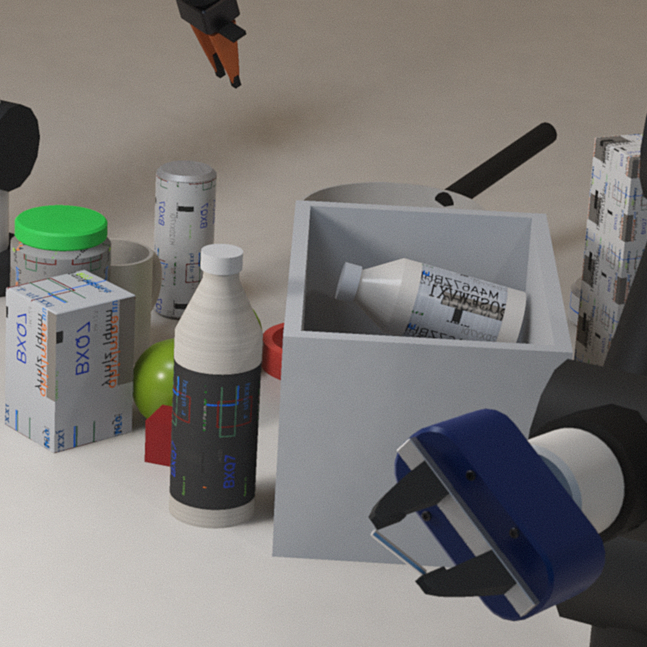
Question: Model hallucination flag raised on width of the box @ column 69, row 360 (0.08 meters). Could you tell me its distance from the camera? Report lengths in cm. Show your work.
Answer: Actual span ≈ 10.0 cm
Opposite edges: (5, 361), (132, 362)
Span in pixels = √((132 - 5)² + (362 - 361)²) = 127 px
Focal length ≈ 2570 px
Distance from the camera = focal length × actual span / span in pixels = 2570 × 10.0 / 127 = 202.4 cm
